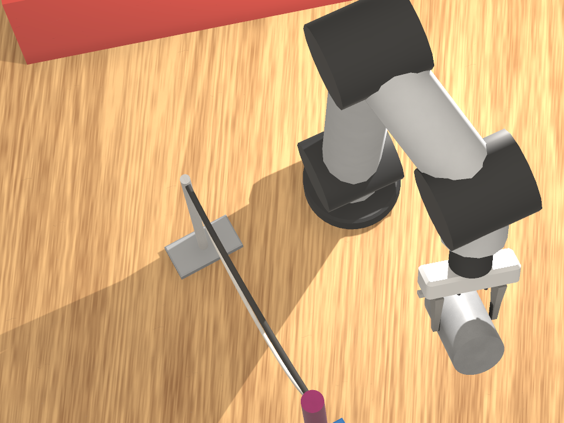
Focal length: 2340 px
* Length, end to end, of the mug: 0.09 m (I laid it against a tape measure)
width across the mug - 0.06 m
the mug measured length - 0.09 m
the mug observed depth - 2.51 m
